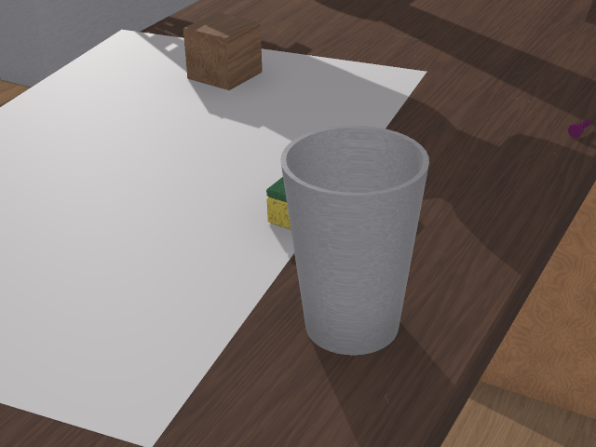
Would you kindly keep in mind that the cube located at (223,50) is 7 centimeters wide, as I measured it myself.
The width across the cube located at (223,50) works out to 7 centimeters.
